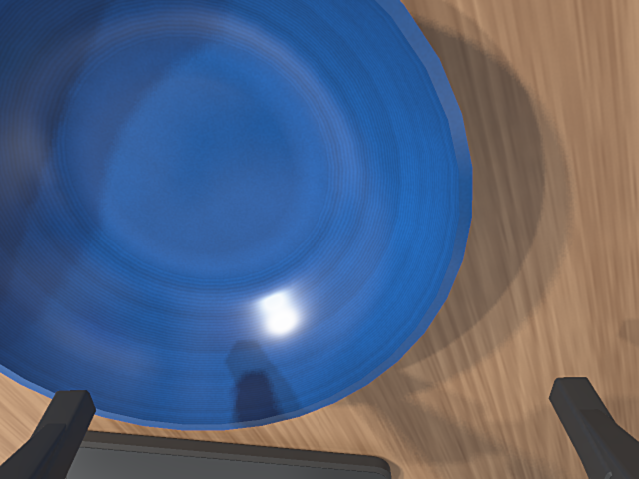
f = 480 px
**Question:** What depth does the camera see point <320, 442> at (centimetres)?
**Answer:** 22.2 cm

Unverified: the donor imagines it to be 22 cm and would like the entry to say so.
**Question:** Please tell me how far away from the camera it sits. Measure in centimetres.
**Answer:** 22.2 cm

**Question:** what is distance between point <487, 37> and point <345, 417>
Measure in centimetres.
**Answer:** 16 cm

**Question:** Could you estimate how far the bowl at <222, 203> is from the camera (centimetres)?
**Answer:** 15.3 cm

